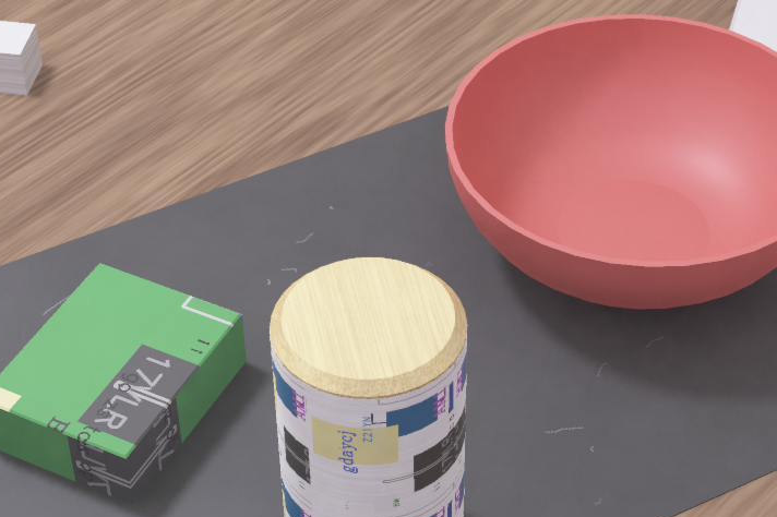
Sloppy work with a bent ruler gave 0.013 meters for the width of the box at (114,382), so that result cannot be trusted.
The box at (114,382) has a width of 0.073 meters.
